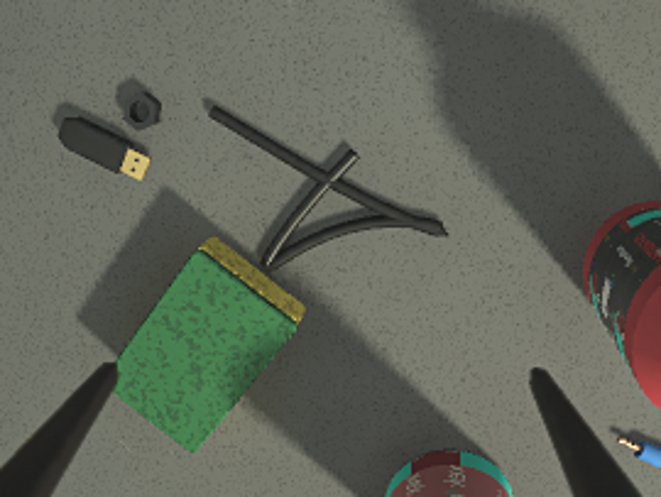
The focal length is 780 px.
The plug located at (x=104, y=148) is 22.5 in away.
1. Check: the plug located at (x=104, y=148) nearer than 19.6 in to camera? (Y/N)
N
